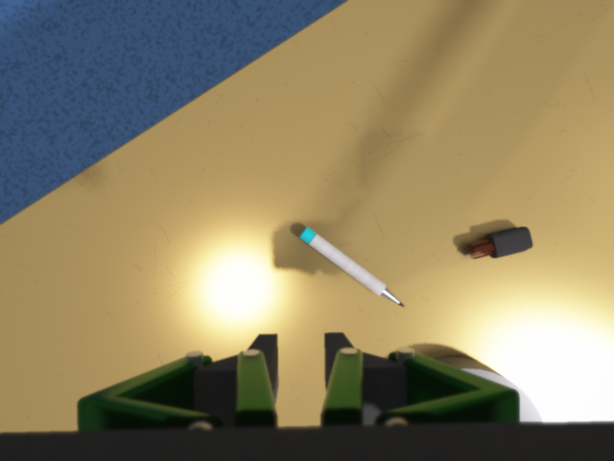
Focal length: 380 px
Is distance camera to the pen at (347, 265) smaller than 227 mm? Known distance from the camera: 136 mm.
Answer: yes
